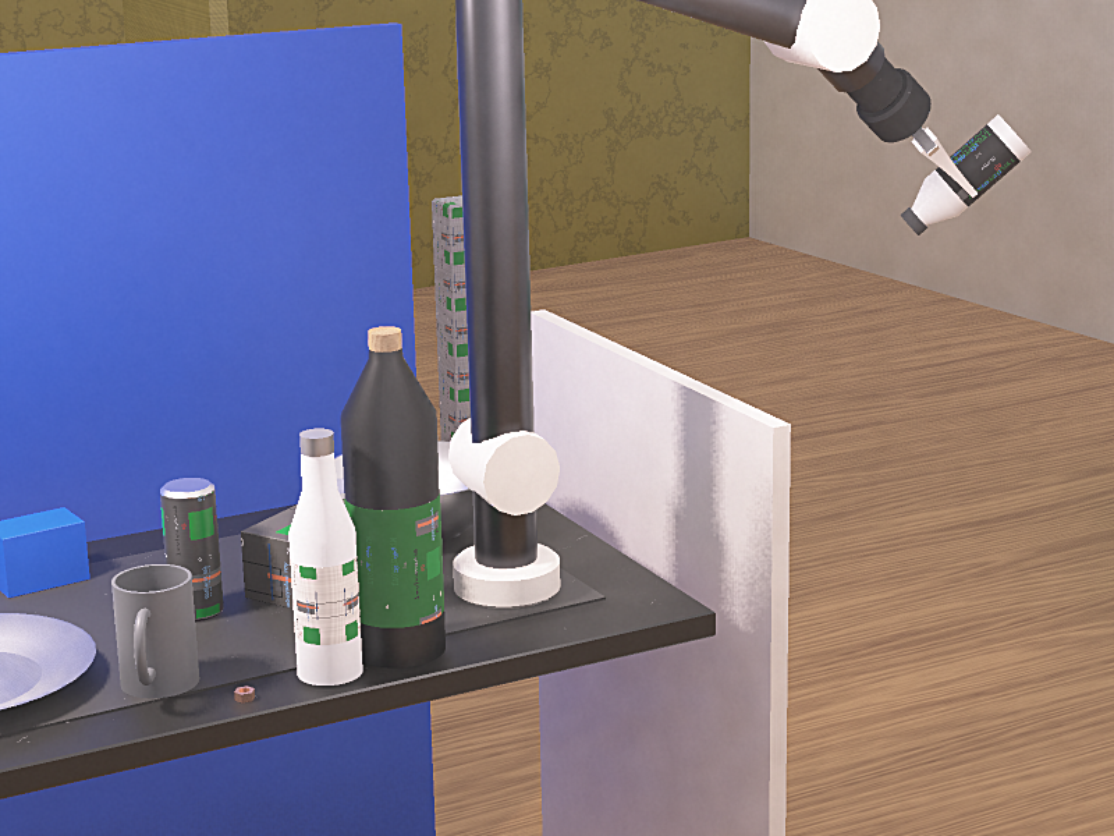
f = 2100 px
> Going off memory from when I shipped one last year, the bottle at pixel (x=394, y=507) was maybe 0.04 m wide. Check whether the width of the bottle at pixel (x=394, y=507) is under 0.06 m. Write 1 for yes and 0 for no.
0
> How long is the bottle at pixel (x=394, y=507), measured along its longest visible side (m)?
approximately 0.32 m
